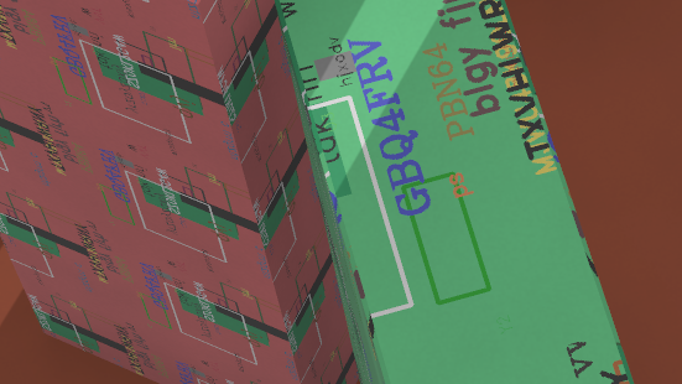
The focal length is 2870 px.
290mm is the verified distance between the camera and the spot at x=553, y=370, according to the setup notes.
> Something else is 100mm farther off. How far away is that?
It works out to 390mm.
